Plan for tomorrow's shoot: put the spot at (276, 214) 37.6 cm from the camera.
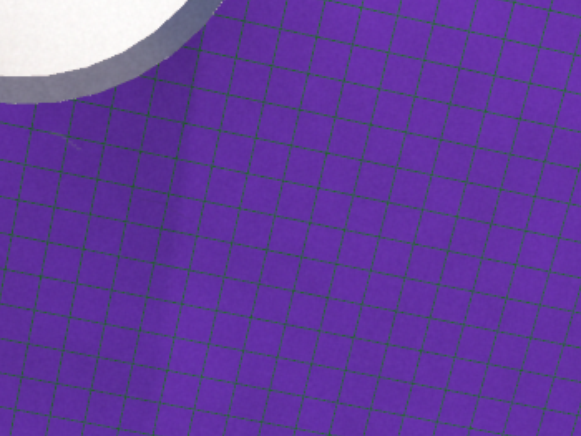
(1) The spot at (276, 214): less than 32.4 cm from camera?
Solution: Yes.
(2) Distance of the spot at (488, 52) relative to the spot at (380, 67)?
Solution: 2.6 cm.
